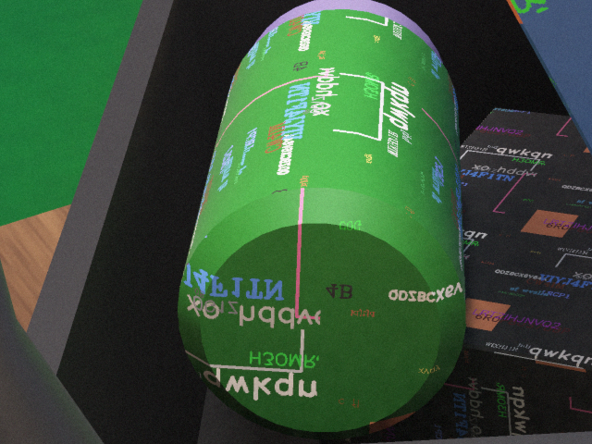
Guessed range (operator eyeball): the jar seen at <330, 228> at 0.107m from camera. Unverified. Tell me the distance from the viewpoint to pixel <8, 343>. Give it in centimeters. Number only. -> 30.4
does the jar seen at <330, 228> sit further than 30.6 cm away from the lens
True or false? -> True
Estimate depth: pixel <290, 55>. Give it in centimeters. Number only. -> 50.3
